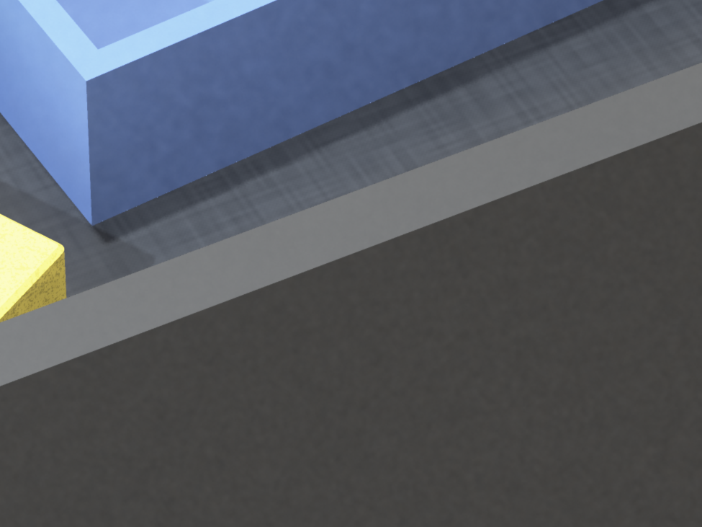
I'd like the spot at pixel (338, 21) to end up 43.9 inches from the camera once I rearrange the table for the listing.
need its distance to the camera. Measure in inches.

Maybe 58.3 inches.

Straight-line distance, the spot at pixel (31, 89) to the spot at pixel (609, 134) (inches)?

About 16.7 inches.

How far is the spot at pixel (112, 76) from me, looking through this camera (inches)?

56.2 inches, roughly.

